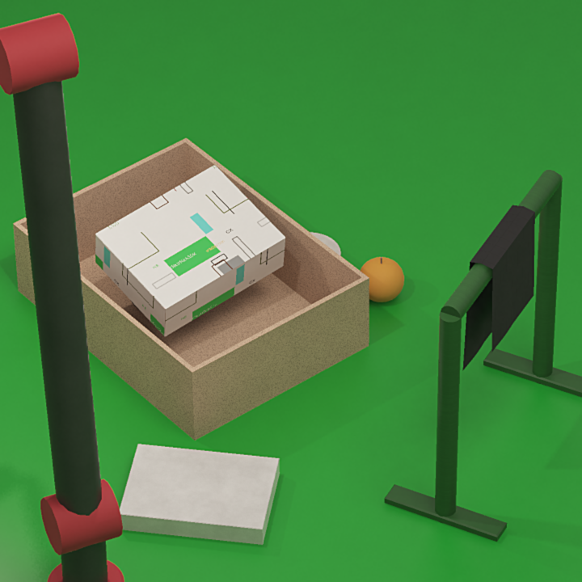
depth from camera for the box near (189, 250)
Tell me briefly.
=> About 4.8m from the camera.
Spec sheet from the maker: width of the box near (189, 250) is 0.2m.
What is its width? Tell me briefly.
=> 0.2m wide.
